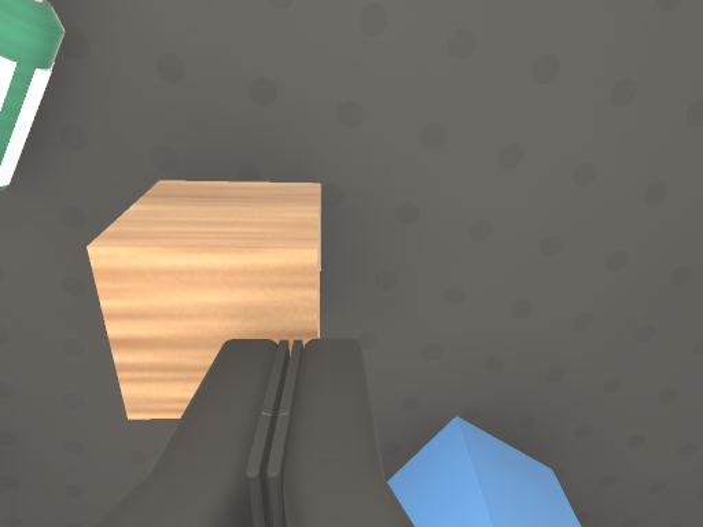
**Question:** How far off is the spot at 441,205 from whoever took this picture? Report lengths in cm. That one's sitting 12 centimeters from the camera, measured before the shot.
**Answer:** 12

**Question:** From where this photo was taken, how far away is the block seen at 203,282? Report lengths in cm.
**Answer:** 8.3

